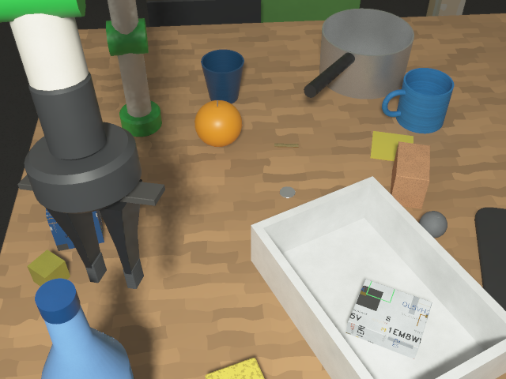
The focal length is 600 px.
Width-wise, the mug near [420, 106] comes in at 0.095 m.
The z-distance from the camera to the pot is 1.217 m.
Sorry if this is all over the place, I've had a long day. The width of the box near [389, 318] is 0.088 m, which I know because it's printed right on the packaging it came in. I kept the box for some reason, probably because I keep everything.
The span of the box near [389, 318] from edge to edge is 0.088 m.
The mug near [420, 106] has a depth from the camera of 1.01 m.
